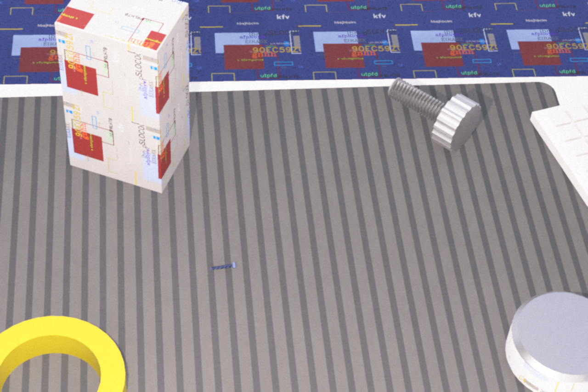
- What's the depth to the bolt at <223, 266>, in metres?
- about 1.067 metres
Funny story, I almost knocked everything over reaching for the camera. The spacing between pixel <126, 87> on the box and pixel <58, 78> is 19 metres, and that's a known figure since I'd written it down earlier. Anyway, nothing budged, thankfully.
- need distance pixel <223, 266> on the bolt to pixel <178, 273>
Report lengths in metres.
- about 0.037 metres
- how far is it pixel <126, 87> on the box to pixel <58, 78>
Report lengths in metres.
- It looks closer to 1.266 metres, so I'd double-check that 19 metres.
